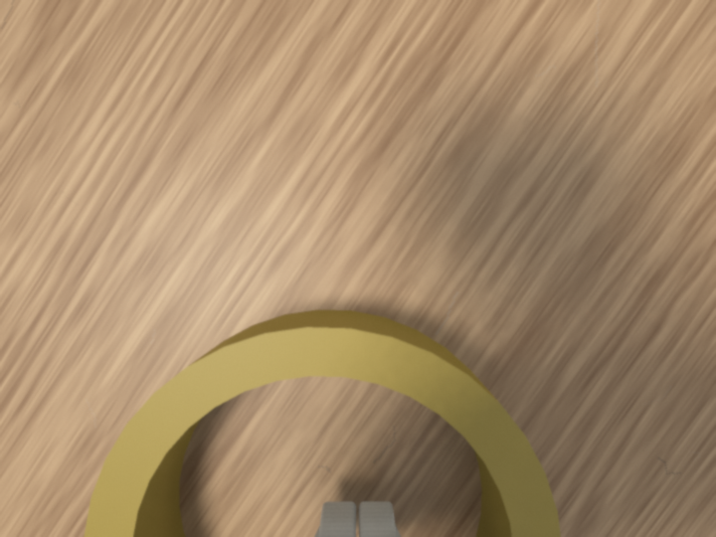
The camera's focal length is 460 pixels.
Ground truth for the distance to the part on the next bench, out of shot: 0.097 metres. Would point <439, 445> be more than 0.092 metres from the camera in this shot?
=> yep
